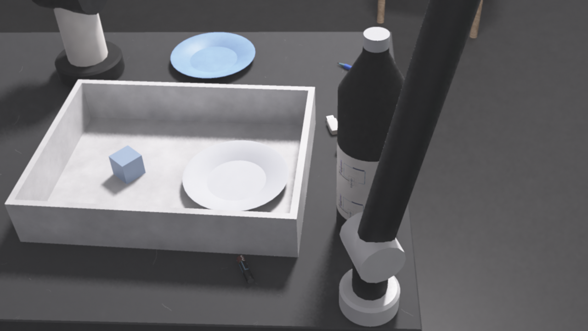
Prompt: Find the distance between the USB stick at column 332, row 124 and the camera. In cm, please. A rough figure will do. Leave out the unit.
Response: 116

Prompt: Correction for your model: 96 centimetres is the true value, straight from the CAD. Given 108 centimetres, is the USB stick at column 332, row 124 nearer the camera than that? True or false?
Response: True.

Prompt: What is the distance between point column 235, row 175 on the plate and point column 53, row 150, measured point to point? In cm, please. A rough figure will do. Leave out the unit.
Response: 23

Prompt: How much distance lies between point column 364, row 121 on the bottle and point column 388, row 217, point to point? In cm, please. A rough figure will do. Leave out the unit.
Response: 11

